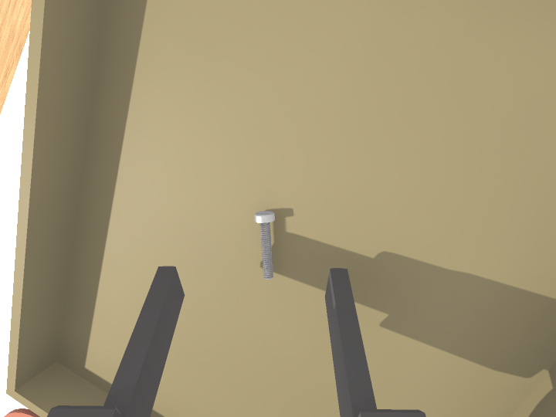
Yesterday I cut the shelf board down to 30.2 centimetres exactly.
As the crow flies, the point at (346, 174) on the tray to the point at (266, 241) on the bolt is 4.7 centimetres.
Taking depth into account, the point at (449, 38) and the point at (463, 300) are 10.3 centimetres apart.
